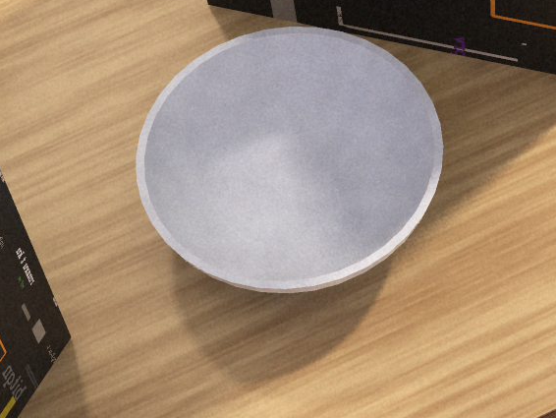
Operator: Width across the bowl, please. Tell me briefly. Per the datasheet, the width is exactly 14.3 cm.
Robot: No need to estimate: it's 14.3 cm.
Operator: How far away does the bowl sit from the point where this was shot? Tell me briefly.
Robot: The camera is 97.1 cm from the bowl.
